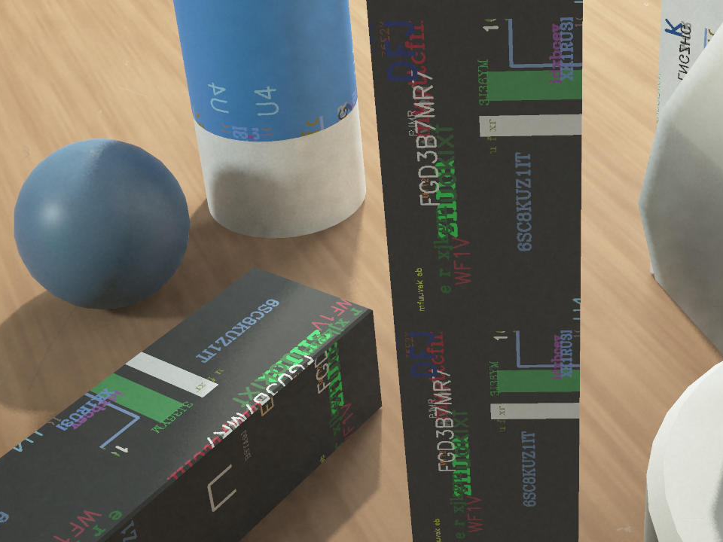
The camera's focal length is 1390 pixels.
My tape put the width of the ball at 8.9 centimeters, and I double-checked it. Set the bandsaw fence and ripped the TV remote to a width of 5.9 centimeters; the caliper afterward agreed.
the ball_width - 8.9 centimeters
